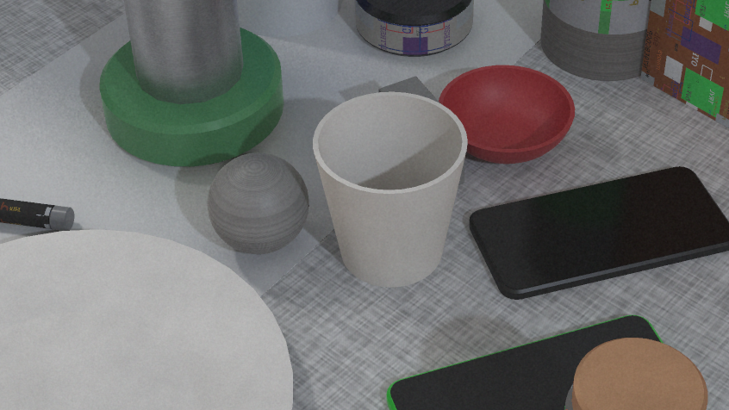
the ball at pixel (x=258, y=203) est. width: 5.8 centimeters.
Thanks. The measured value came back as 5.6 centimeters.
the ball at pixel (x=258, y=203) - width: 5.6 centimeters.
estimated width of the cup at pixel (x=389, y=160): 7.4 centimeters.
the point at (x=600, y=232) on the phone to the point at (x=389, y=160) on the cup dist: 12.9 centimeters.
